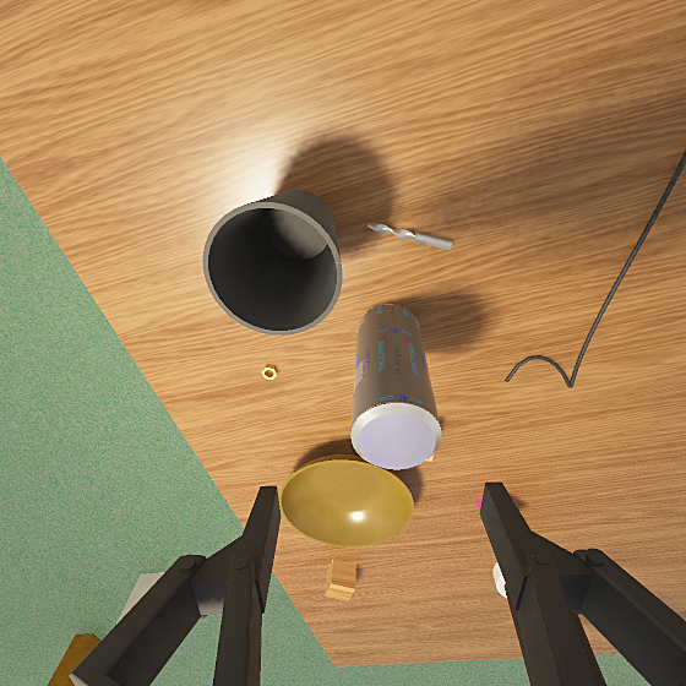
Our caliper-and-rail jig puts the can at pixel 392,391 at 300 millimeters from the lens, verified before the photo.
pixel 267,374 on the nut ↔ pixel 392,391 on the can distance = 231 millimeters.
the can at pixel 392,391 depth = 300 millimeters.
